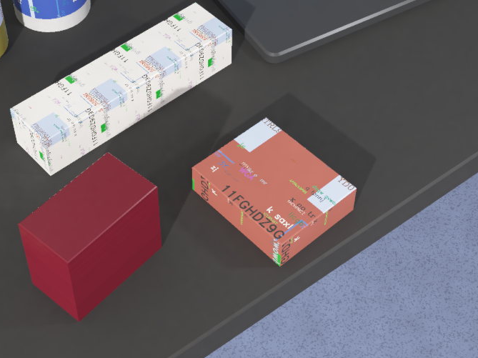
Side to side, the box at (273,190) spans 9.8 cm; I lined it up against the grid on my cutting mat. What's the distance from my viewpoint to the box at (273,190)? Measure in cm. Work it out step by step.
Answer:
Physical span = 9.8 cm (as stated)
Endpoints: (225, 145), (323, 232)
Span in pixels = sqrt((323 - 225)^2 + (232 - 145)^2) = 131 px
Focal length: about 990 px
Depth = focal length * physical span / span in pixels = 990 * 9.8 / 131 = 74.1 cm
